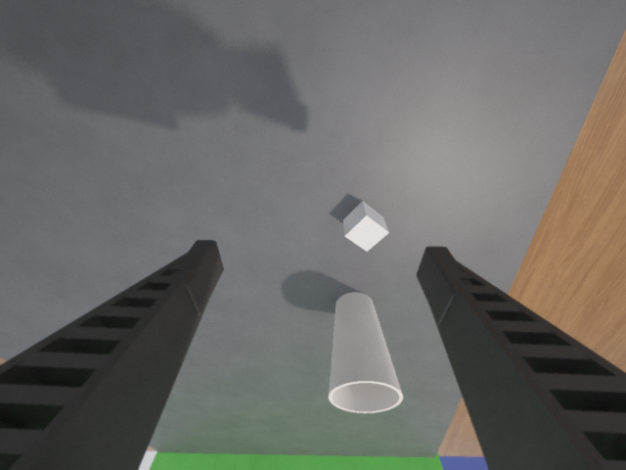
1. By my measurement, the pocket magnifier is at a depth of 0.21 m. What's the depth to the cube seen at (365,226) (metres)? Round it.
Maybe 0.21 m.
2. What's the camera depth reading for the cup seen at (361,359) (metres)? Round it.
Maybe 0.22 m.
